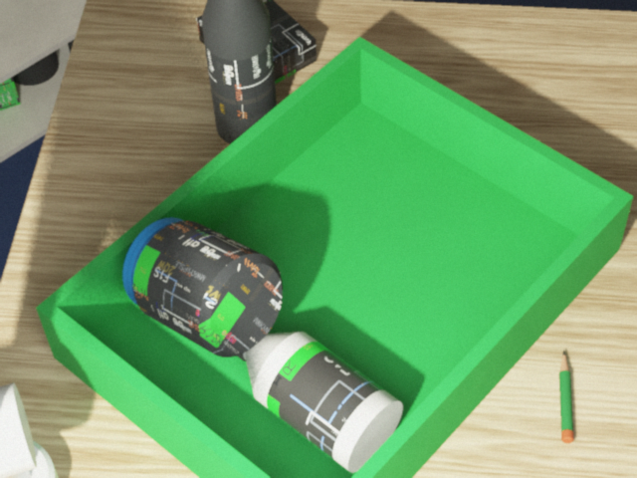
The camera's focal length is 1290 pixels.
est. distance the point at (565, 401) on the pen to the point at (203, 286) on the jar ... 12.2 inches
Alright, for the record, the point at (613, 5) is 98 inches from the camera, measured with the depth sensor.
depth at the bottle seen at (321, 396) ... 38.6 inches
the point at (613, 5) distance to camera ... 98 inches
